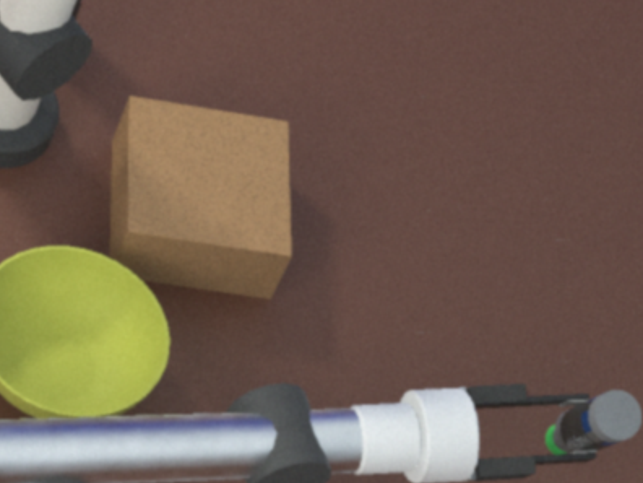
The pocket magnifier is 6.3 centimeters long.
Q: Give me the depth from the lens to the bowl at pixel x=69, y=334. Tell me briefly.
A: 265 centimeters from the camera.
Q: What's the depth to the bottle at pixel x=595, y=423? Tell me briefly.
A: Estimated at 252 centimeters.
